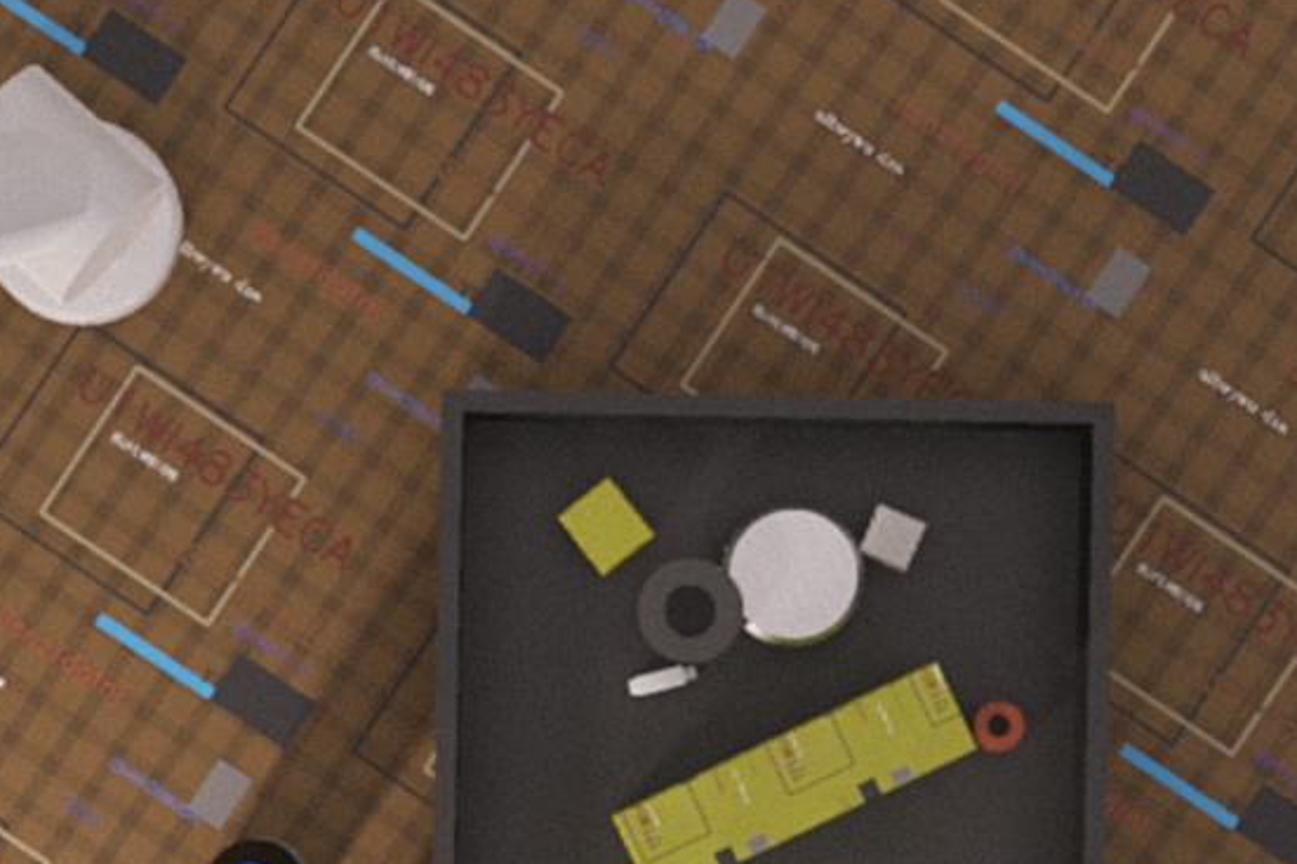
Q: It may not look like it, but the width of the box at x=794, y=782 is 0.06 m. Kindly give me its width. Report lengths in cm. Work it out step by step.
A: Real size = 6.0 cm (as stated)
No estimate is needed, so the answer is 6.0 cm.
